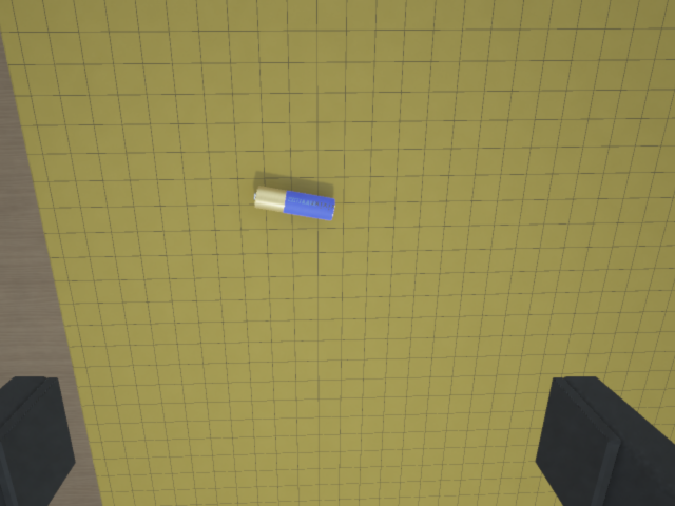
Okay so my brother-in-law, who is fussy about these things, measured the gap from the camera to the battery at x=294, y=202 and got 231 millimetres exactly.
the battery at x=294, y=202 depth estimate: 231 millimetres
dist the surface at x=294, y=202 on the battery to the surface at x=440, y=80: 97 millimetres
